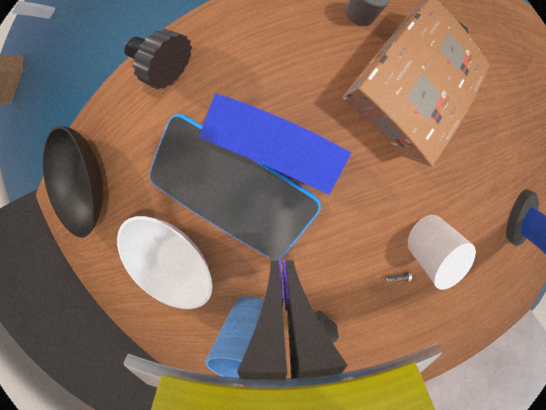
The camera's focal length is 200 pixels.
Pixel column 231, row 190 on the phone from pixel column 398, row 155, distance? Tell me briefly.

Estimated: 147 millimeters.

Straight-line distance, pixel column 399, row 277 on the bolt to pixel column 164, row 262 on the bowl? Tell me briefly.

Close to 272 millimeters.

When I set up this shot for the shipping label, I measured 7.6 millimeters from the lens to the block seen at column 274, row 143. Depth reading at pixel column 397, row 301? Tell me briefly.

About 210 millimeters.

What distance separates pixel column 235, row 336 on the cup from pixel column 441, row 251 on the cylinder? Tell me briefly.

It comes to 198 millimeters.

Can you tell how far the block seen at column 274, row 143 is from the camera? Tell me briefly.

7.6 millimeters can't be right. It looks like about 117 millimeters.

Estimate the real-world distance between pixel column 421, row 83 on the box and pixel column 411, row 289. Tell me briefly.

roughly 232 millimeters

